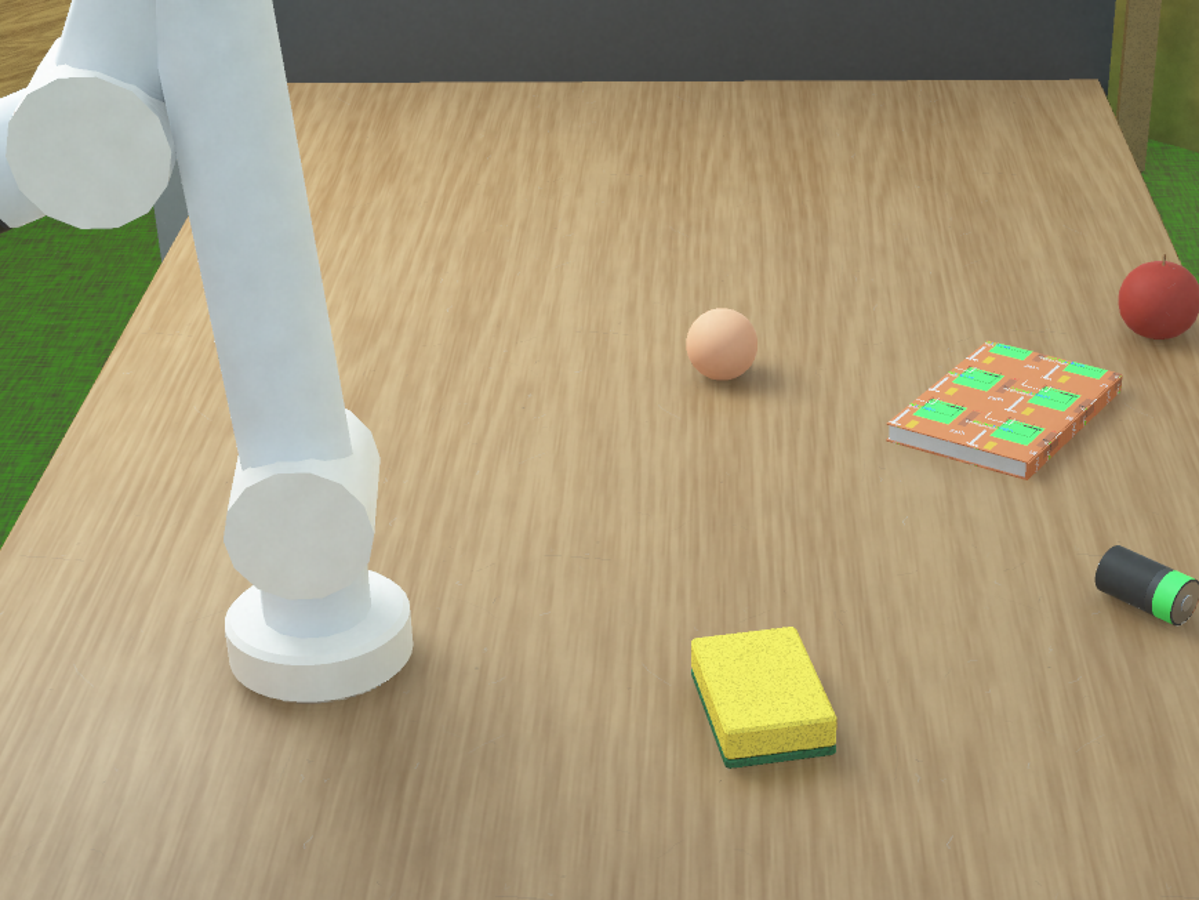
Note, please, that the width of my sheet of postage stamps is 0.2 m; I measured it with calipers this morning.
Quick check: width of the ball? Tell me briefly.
Looks like 0.06 m.
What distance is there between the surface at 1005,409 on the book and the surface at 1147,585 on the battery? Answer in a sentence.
That's roughly 0.28 m.
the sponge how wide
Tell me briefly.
Something like 0.07 m.
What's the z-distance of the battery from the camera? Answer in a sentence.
The battery sits about 1.42 m away.
